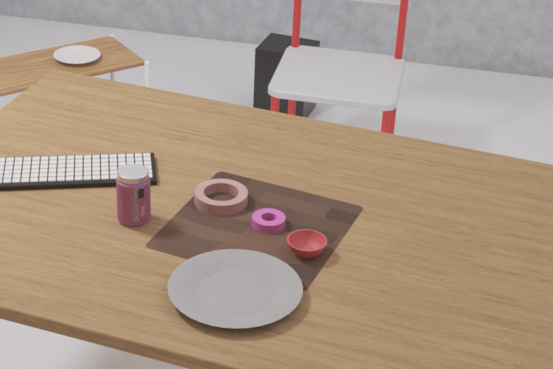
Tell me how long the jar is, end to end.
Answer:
0.13 m.
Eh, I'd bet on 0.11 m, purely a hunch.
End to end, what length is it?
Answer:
0.13 m.
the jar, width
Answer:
0.07 m.
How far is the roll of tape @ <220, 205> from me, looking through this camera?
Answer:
2.22 m.
